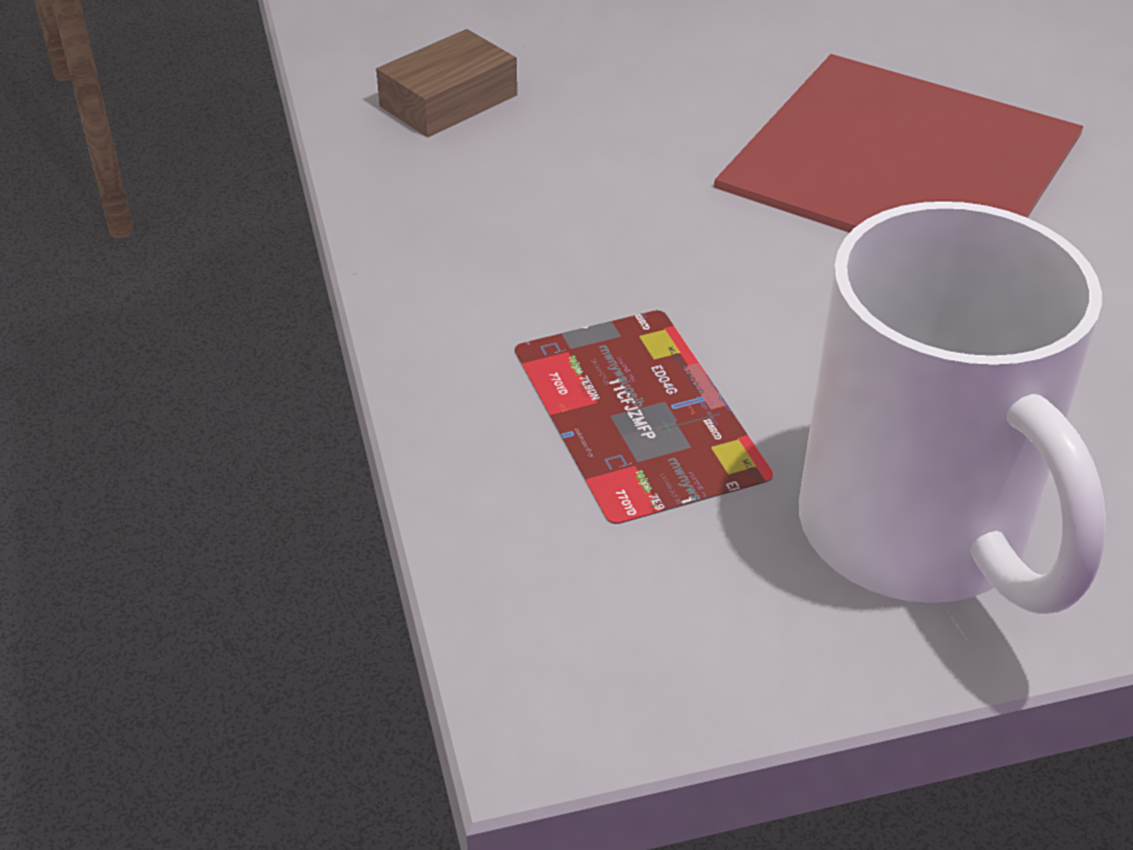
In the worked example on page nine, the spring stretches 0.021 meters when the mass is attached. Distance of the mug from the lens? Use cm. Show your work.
Real span ≈ 10.8 cm
Endpoints: (944, 601), (981, 206)
Span in the image = sqrt((981 - 944)^2 + (601 - 206)^2) = 397 px
Focal length ≈ 1530 px
Depth = focal length * real span / span in the image = 1530 * 10.8 / 397 = 41.6 cm
